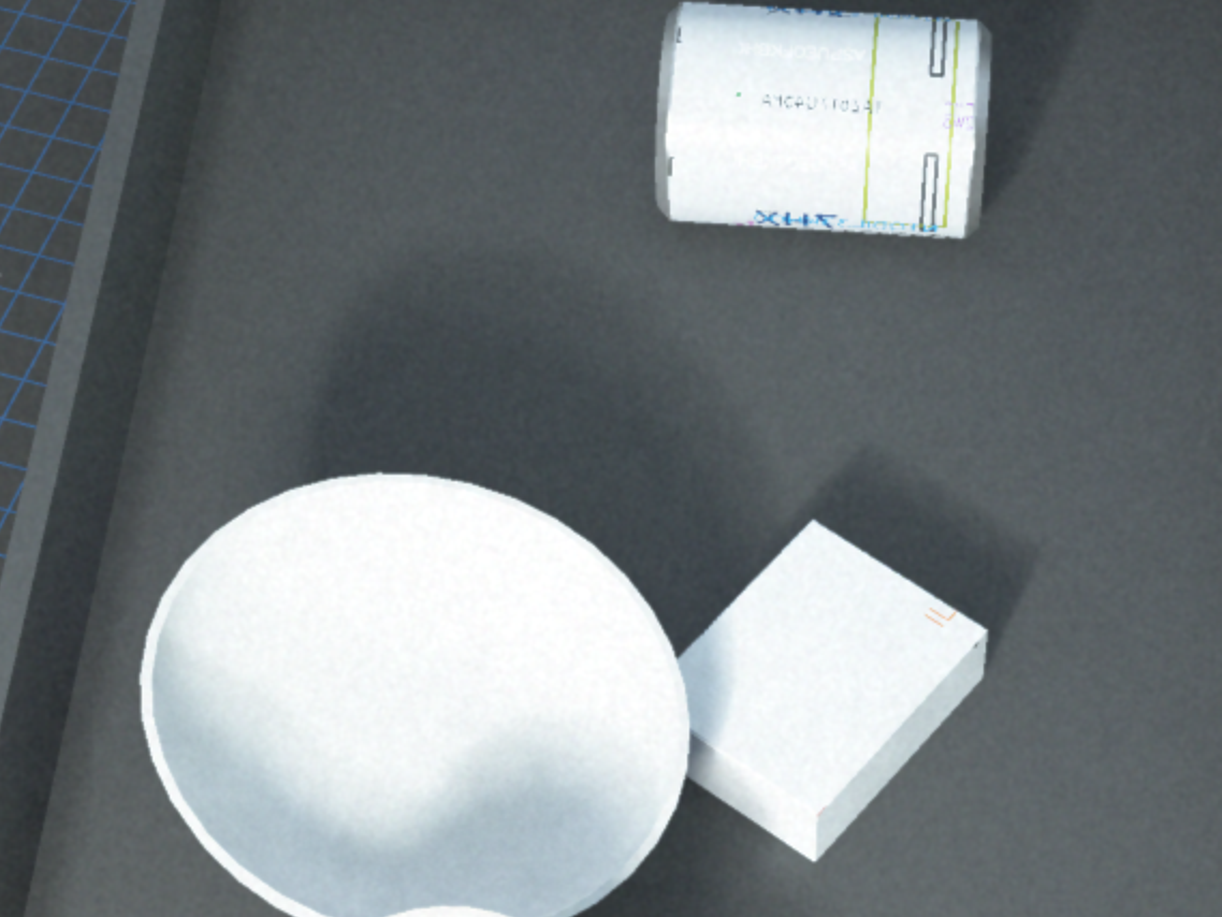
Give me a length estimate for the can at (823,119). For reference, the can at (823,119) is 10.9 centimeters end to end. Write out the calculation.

True size ≈ 10.9 cm (as stated)
So the length is 10.9 cm.
